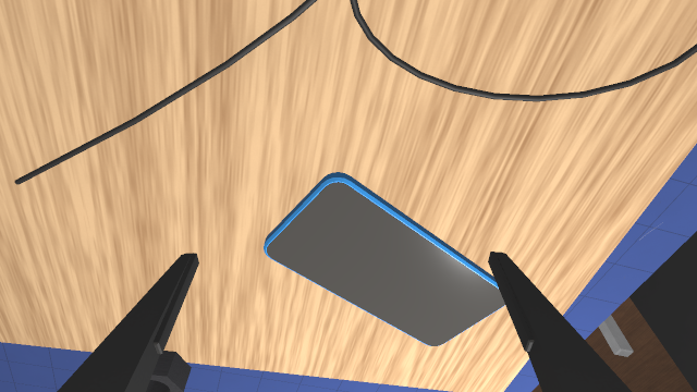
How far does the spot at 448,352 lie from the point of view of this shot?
approximately 32.5 cm
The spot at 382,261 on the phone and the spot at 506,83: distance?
approximately 12.1 cm
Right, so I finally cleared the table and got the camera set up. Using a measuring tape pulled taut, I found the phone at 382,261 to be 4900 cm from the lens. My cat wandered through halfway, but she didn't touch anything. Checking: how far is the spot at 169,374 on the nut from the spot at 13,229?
approximately 14.2 cm
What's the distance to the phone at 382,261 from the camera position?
4900 cm can't be right. It looks like about 25.7 cm.
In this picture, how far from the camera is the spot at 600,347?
approximately 182.6 cm
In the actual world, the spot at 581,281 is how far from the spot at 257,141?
approximately 22.5 cm
